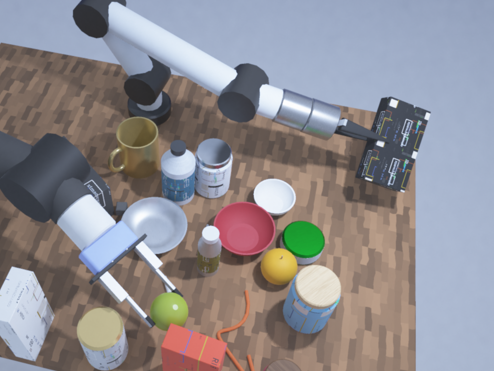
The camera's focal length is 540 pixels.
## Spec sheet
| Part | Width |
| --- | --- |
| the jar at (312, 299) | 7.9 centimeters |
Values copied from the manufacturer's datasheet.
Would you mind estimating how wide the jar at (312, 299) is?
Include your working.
Real size ≈ 7.9 cm (from the question)
There's nothing to calculate: the width is 7.9 cm.
